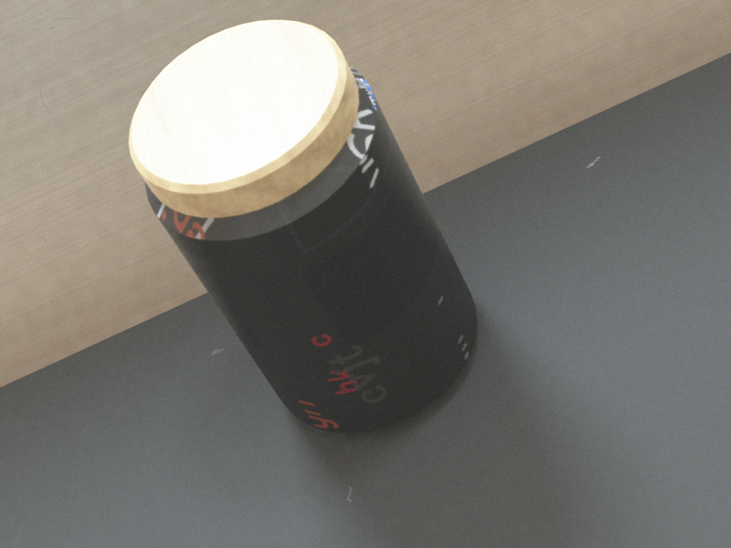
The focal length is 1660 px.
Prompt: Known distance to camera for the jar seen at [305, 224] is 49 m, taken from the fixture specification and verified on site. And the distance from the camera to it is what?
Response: 49 m can't be right. It looks like about 49.1 centimeters.

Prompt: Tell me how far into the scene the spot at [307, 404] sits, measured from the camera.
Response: Roughly 56.2 centimeters

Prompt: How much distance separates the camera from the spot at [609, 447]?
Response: Roughly 53.6 centimeters

